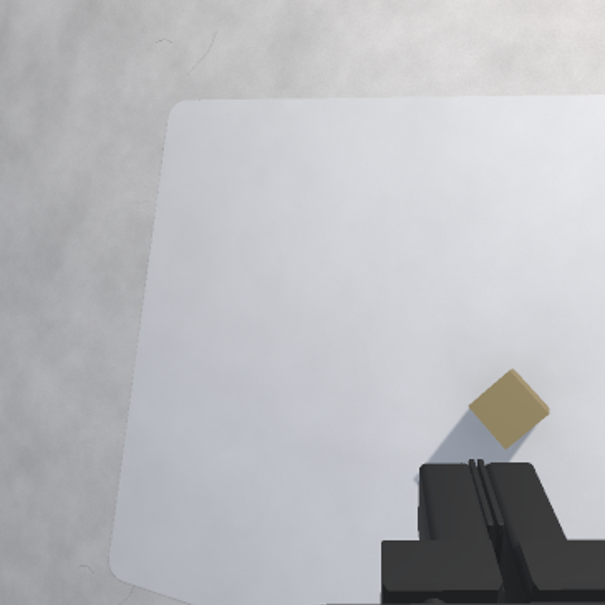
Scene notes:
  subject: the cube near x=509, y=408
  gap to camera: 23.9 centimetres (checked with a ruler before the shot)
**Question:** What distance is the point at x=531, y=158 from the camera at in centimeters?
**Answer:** 26.6 centimeters

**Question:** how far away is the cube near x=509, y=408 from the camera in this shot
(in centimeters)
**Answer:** 23.9 centimeters

